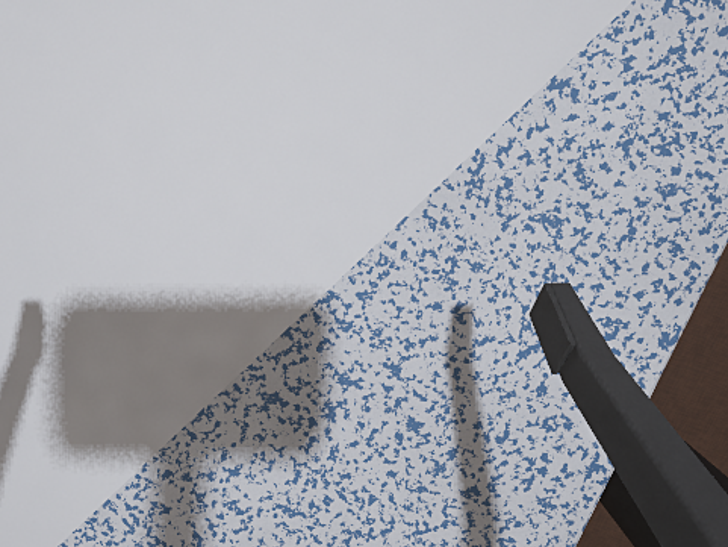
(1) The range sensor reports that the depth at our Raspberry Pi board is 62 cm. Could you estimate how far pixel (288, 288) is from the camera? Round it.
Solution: About 16 cm from the camera.
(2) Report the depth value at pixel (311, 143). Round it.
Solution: It's about 16 cm away.
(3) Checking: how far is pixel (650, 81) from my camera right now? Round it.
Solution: Pixel (650, 81) sits about 16 cm away.
